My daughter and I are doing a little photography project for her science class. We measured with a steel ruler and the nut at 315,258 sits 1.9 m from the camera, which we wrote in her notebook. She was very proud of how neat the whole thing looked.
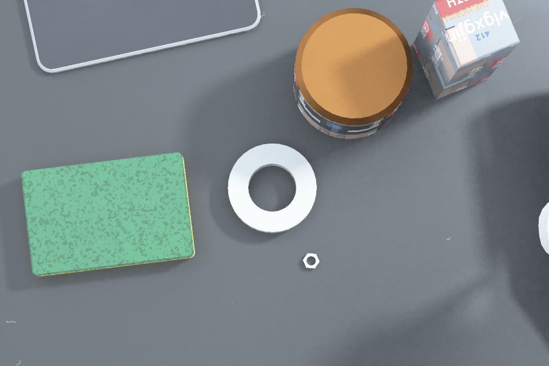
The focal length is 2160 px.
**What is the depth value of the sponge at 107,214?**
The depth is 1.88 m.

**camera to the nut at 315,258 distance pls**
The camera is 1.9 m from the nut at 315,258.

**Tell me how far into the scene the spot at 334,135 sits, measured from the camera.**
The depth is 1.89 m.

